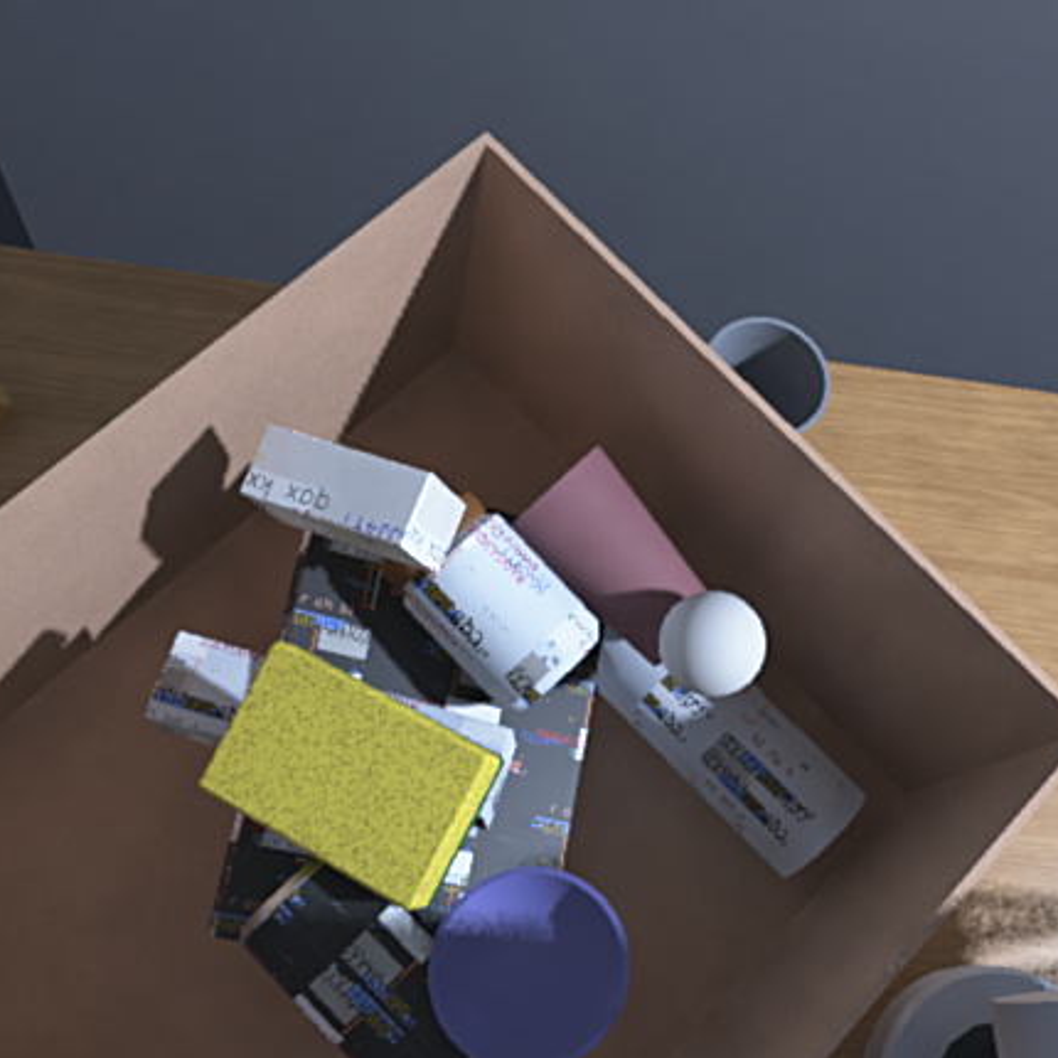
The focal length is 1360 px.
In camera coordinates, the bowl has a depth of 0.6m.
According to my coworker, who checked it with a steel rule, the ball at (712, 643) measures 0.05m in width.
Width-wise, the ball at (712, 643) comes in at 0.05m.
